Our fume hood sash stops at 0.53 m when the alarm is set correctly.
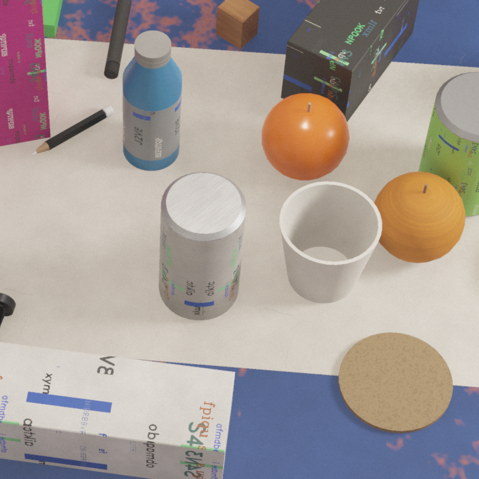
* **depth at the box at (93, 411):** 1.25 m
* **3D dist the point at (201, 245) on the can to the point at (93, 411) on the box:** 0.15 m
